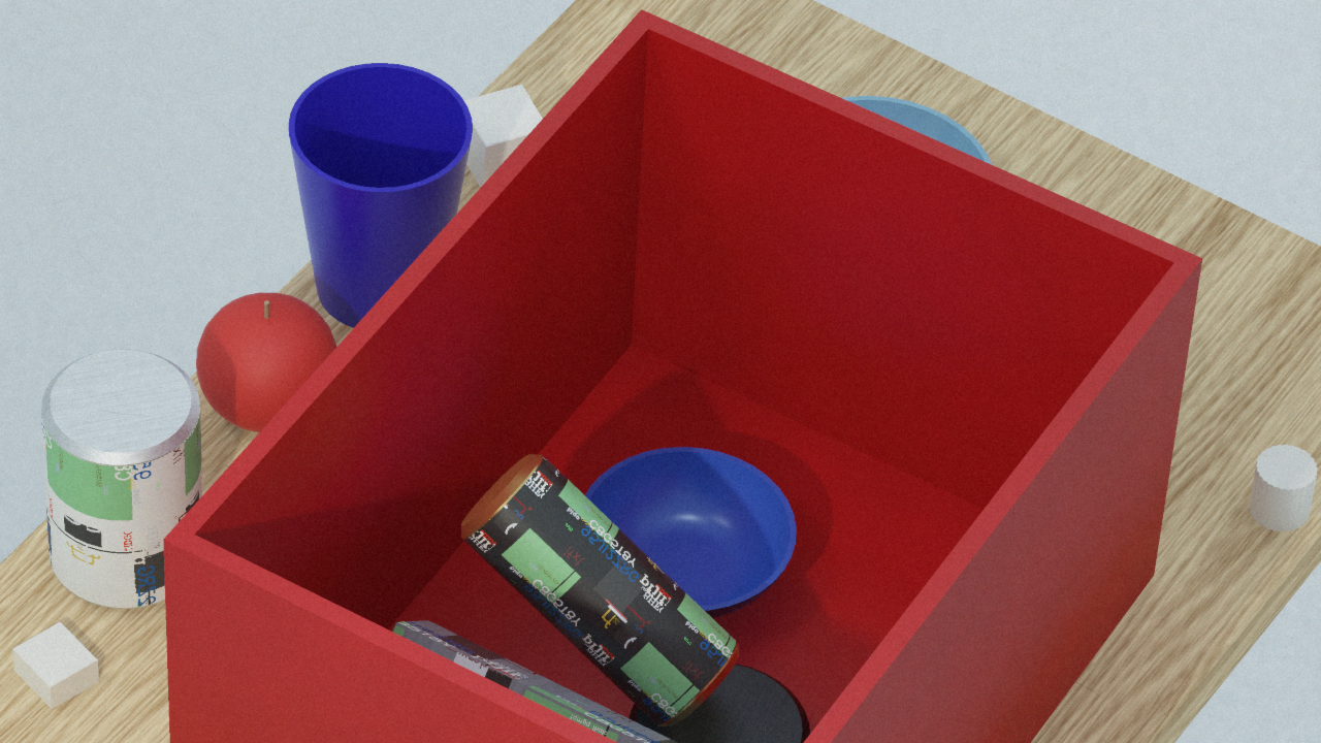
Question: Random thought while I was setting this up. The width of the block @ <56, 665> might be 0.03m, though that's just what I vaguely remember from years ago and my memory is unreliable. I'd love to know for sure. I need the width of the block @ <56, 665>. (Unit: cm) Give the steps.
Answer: Depth ≈ 276.8 cm
Opposite edges: (26, 682), (85, 648)
Span in pixels = √((85 - 26)² + (682 - 648)²) = 68 px
Focal length ≈ 5890 px
True span = depth × span in pixels / focal length = 276.8 × 68 / 5890 = 3.2 cm
